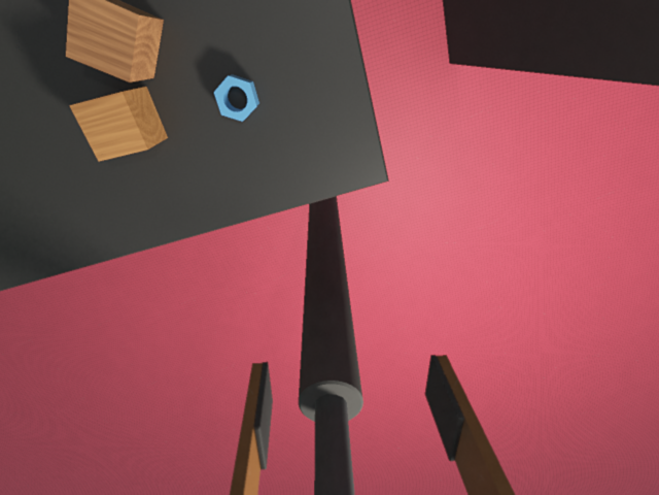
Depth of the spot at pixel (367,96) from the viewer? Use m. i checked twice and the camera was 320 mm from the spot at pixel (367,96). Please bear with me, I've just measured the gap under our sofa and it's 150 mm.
0.32m
